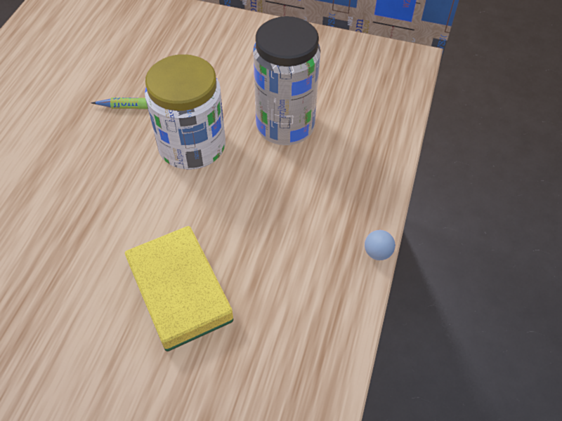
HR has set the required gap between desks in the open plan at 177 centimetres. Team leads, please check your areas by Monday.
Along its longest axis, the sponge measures 12 centimetres.
